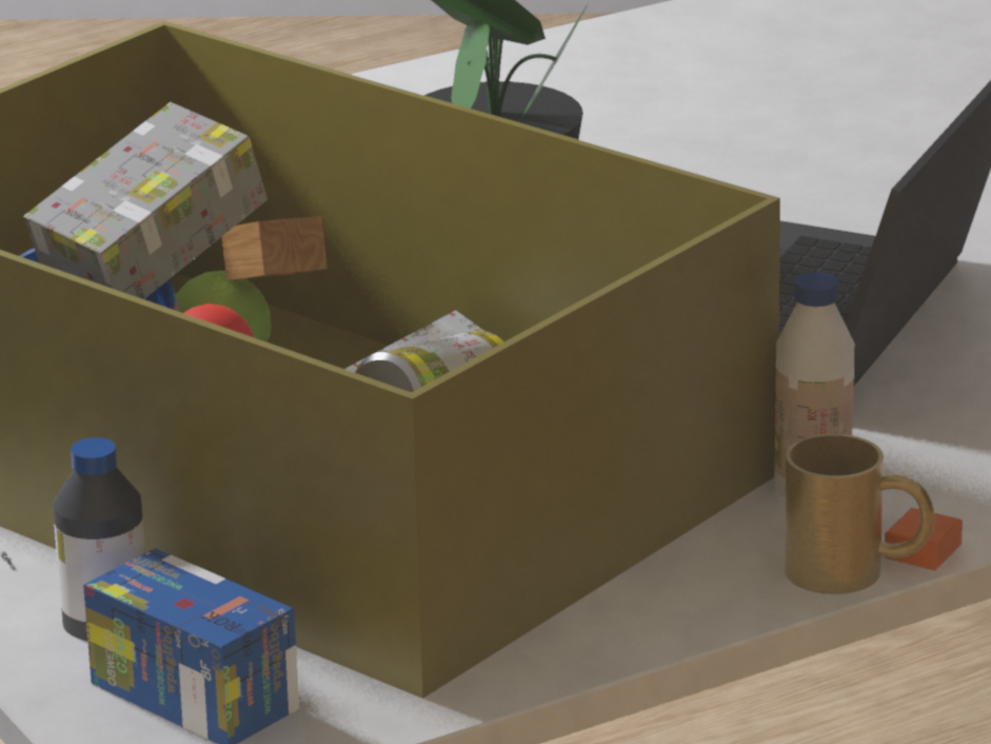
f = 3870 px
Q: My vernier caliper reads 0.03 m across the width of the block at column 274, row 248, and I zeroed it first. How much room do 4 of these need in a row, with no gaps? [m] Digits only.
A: 0.12
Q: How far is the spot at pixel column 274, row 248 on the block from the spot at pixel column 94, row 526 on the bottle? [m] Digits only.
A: 0.28
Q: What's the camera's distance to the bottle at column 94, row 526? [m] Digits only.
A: 1.85
